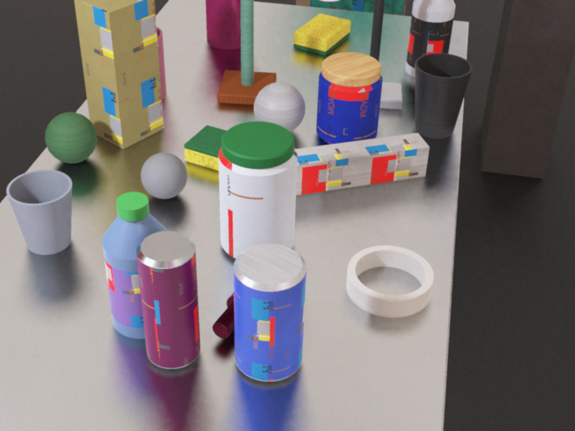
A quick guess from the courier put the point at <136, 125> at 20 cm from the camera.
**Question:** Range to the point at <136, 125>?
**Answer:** 114.3 cm

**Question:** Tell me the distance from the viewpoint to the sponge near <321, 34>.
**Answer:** 139.5 cm

